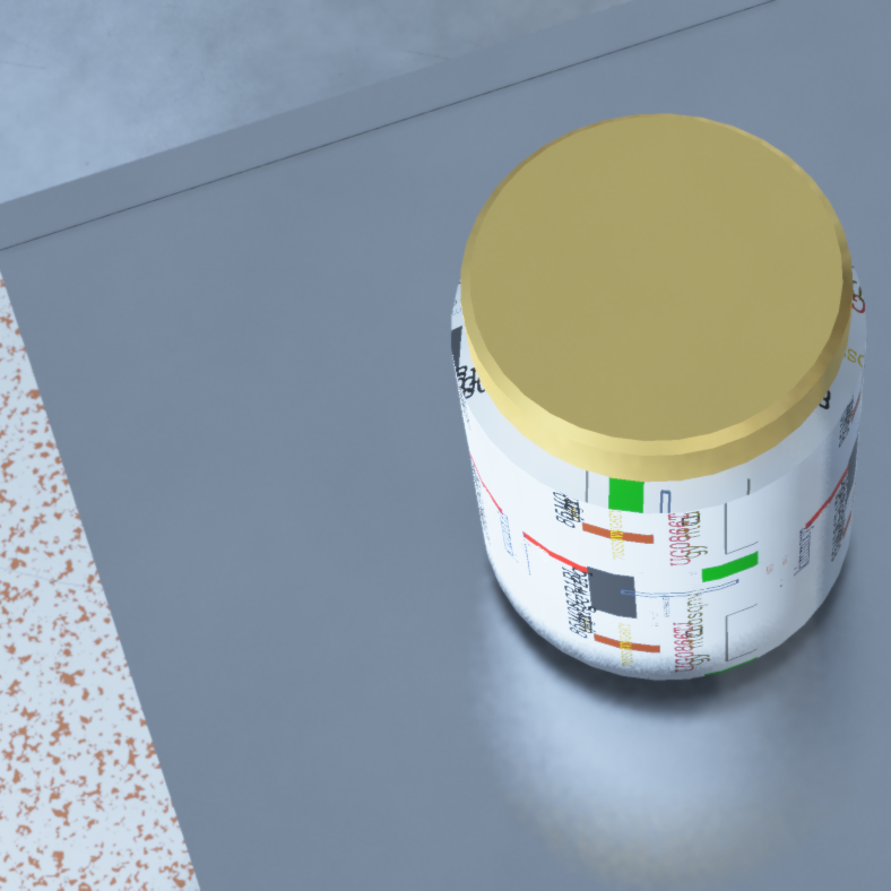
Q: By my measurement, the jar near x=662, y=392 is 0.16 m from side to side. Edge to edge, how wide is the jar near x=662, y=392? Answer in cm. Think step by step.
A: Physical size ≈ 16.0 cm (given)
There's nothing to calculate: the width is 16.0 cm.
